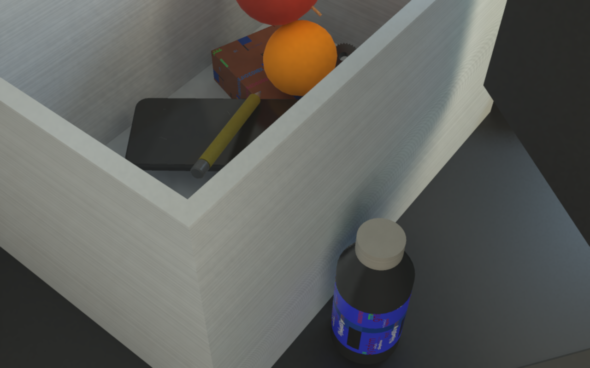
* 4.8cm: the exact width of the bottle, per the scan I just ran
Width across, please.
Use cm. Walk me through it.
Actual span = 4.8 cm (your figure)
So the width is 4.8 cm.
